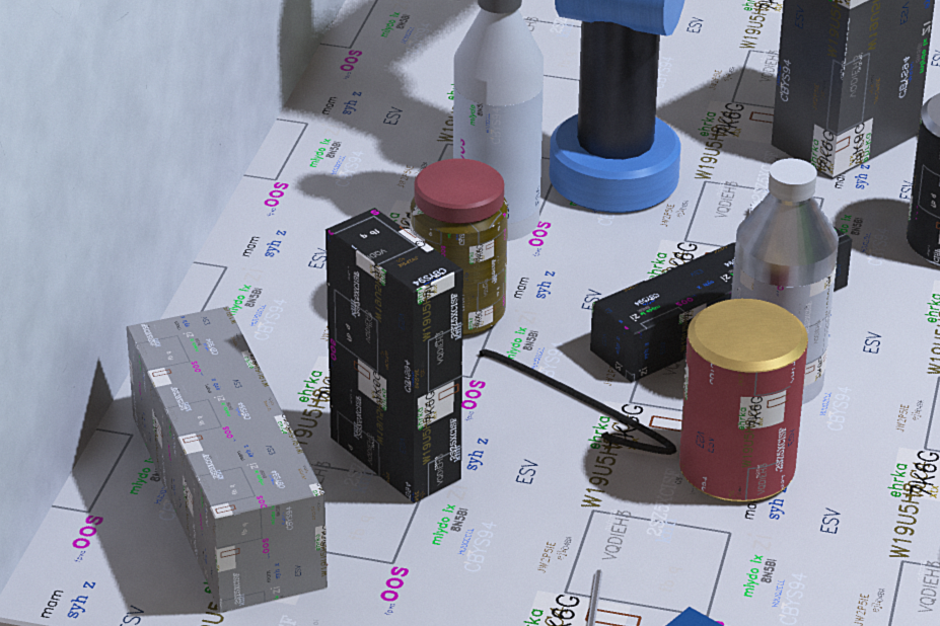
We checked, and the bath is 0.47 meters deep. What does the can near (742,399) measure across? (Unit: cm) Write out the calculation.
Distance from the camera ≈ 178.1 cm
Endpoints: (683, 395), (801, 405)
Apparent size = sqrt((801 - 683)^2 + (405 - 395)^2) = 118 px
Focal length ≈ 2890 px
Actual size = distance from the camera * apparent size / focal length = 178.1 * 118 / 2890 = 7.3 cm
